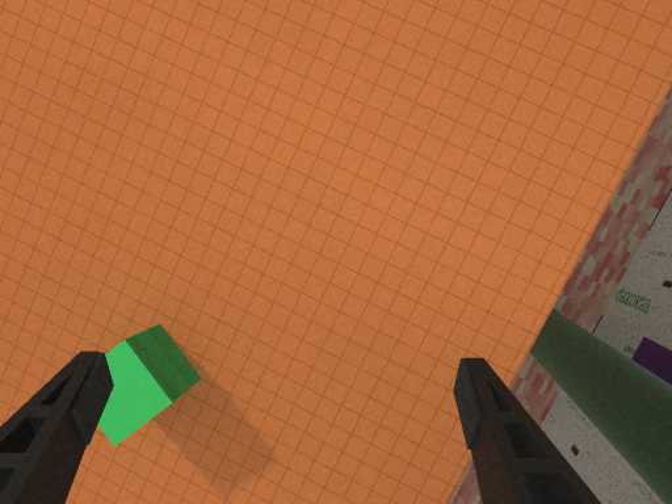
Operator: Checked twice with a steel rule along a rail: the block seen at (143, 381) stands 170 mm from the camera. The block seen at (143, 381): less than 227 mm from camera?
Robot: Yes
